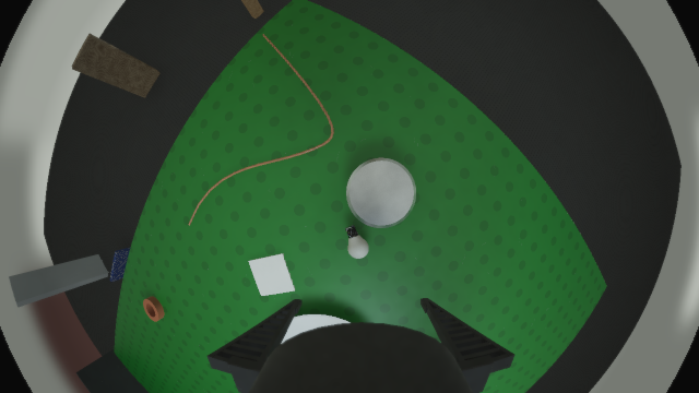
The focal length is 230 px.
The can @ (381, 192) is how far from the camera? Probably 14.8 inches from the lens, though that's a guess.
10.7 inches.

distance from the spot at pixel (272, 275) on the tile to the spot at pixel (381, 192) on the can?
7.8 inches.

